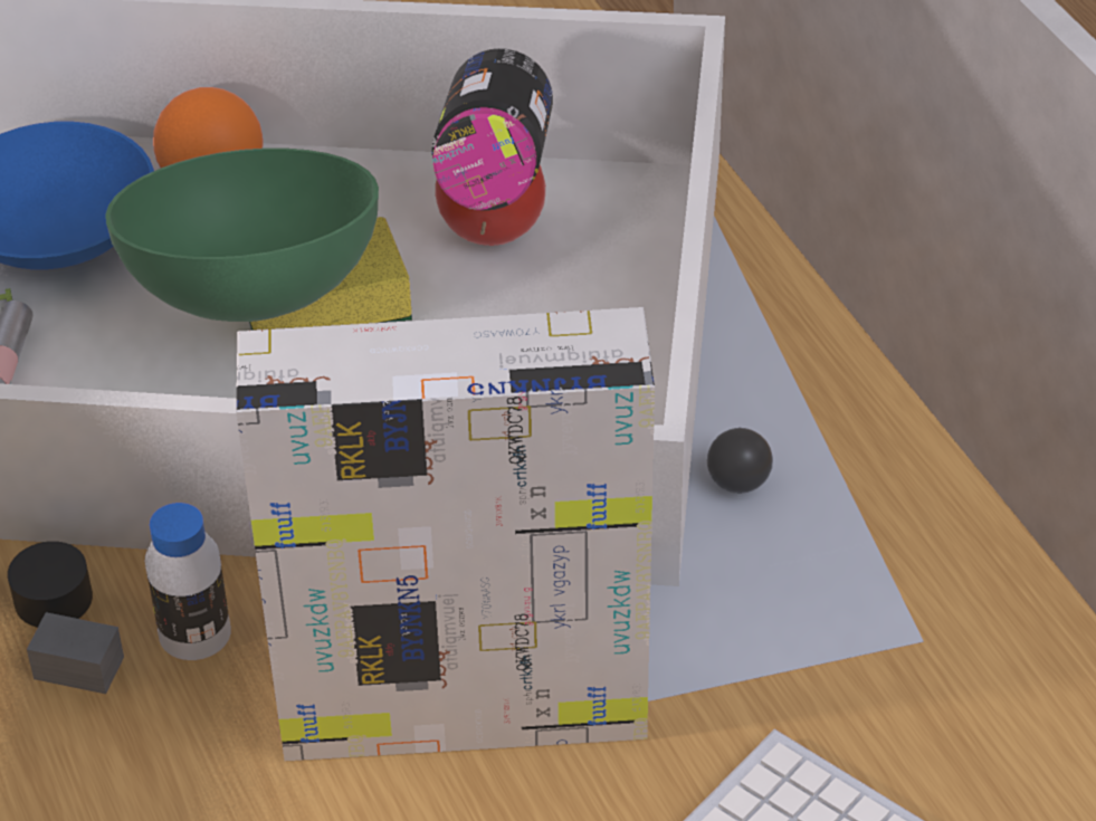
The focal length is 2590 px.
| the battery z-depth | 1.66 metres. |
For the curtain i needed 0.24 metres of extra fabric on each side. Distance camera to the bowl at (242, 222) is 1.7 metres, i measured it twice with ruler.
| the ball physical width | 0.04 metres. |
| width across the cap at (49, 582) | 0.05 metres. |
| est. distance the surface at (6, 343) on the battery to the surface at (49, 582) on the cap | 0.22 metres. |
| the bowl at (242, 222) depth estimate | 1.7 metres. |
